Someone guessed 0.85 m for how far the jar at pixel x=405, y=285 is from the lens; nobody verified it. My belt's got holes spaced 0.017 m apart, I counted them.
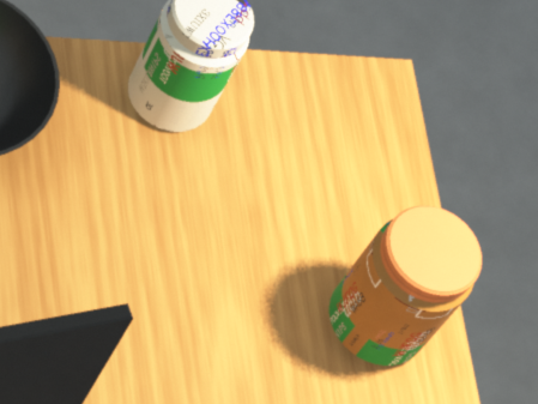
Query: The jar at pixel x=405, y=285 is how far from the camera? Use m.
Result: Maybe 1.43 m.
